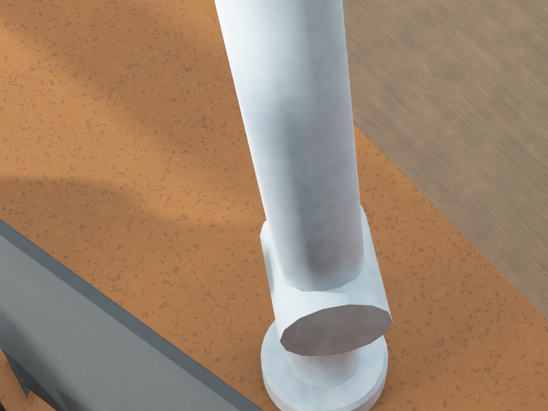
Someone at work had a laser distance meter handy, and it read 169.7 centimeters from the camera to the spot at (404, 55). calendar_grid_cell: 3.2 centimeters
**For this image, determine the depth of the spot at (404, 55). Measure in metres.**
1.697 m

